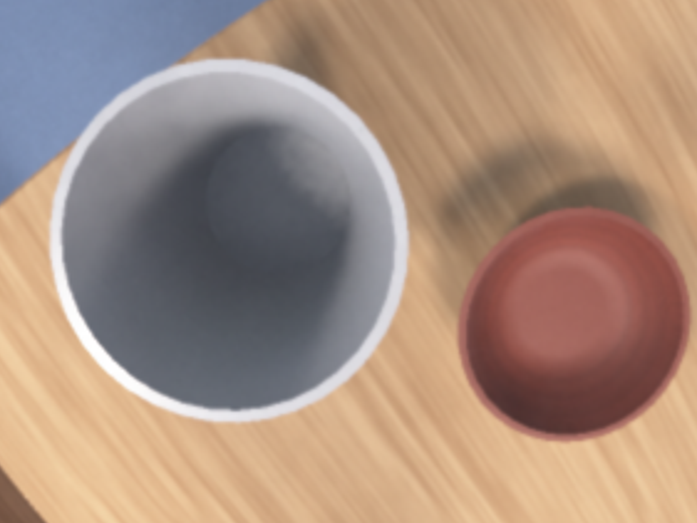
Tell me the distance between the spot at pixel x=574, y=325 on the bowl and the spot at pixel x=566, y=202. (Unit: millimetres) Roughly 50mm.
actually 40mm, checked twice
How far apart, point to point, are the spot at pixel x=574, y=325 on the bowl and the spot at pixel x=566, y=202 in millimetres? 40mm.
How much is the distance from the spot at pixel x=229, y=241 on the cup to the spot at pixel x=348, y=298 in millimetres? Roughly 66mm.
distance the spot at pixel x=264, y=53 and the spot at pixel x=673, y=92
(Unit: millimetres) Roughly 129mm.
